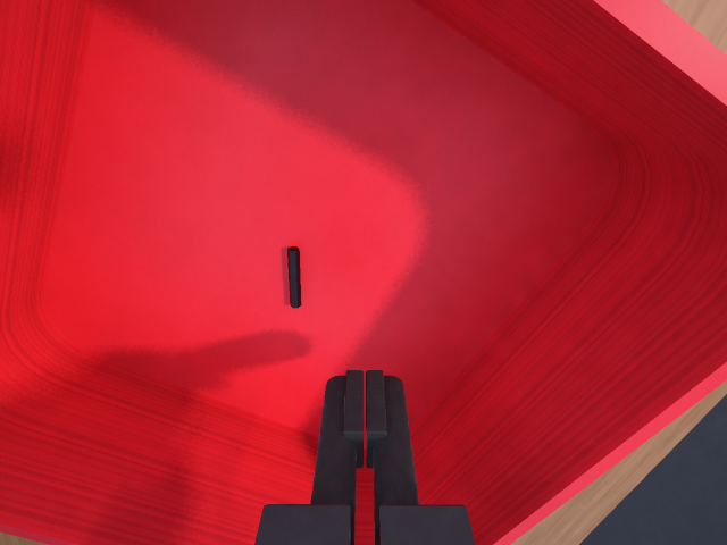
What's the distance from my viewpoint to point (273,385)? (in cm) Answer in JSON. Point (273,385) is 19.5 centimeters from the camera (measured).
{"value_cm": 19.5}

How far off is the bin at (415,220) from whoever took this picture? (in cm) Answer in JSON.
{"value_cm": 15.4}

